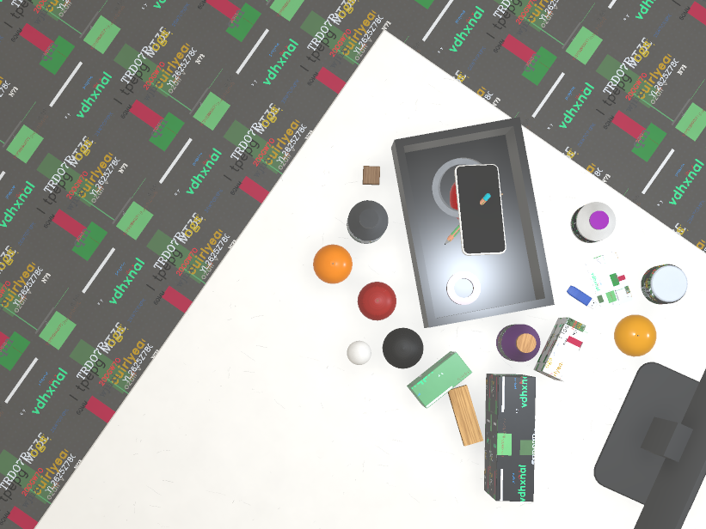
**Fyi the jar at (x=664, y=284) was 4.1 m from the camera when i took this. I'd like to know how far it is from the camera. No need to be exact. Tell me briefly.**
4.1 m.

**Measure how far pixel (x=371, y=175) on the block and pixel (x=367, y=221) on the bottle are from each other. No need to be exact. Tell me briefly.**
It comes to 0.2 m.

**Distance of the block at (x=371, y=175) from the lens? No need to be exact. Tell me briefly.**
It's 4.2 m away.

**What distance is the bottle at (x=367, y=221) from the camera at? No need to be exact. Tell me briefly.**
4 m from the camera.

